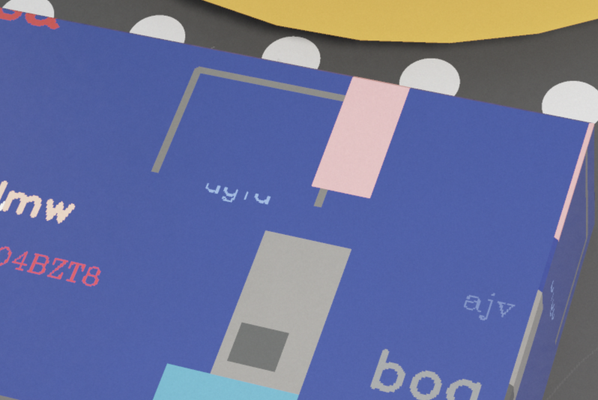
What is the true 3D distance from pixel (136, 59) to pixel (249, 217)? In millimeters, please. 48 mm
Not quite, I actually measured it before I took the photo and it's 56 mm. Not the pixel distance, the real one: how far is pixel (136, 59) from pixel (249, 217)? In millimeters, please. 56 mm
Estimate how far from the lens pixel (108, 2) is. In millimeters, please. 607 mm
